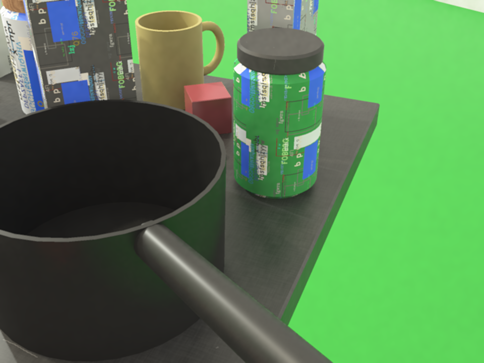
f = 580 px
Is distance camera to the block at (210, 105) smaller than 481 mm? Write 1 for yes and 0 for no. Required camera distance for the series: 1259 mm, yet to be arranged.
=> 0
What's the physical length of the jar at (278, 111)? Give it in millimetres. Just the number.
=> 140
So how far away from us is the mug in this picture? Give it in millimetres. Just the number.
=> 602
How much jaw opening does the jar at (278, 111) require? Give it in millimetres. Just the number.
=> 71
